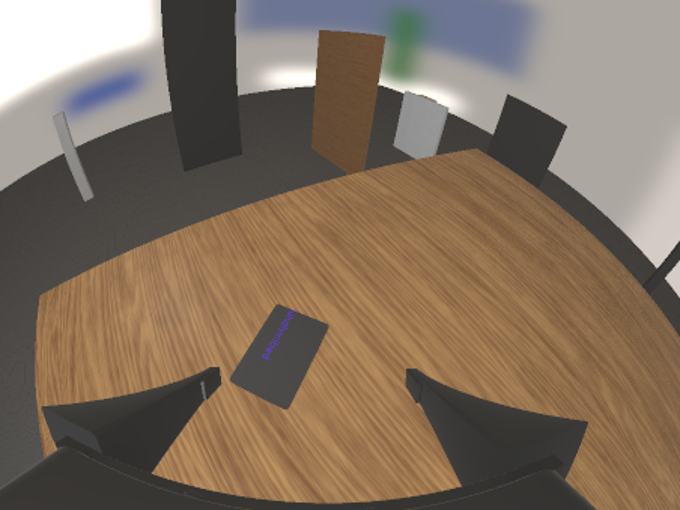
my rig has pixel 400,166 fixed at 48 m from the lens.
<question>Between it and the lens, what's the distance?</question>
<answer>That 48 m doesn't fit this picture. I'd estimate 48 centimeters.</answer>
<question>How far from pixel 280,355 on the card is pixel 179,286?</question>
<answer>13 centimeters</answer>
